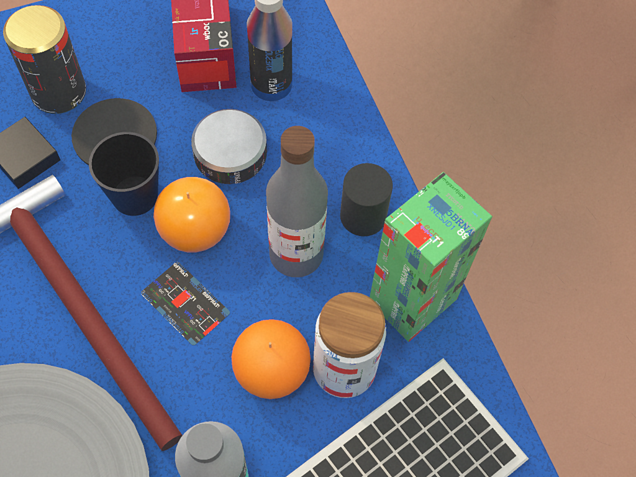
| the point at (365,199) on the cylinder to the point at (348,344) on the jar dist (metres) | 0.197 |
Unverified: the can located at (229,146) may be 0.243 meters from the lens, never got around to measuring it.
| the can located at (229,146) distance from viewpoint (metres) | 1.017 |
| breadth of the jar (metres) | 0.062 |
